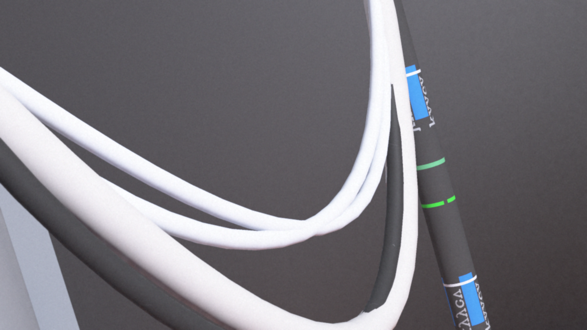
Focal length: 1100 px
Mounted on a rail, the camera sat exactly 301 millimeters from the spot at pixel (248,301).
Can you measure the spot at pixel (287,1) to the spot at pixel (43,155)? Straight line: 612 millimeters.
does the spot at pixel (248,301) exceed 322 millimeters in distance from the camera Nope
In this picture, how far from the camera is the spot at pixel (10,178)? Depth: 234 millimeters.
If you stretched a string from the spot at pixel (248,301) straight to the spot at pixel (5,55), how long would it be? I get 587 millimeters.
